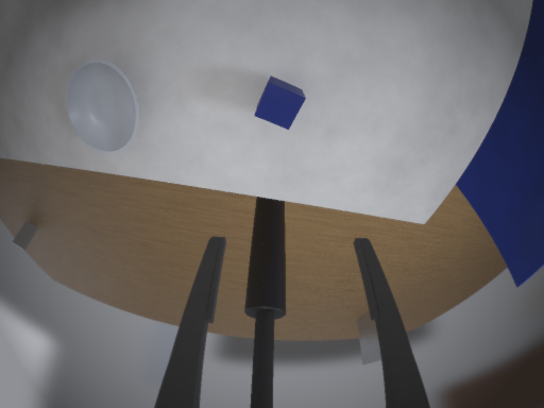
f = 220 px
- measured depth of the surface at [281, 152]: 7.4 inches
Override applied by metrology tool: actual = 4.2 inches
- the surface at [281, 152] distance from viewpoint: 4.2 inches
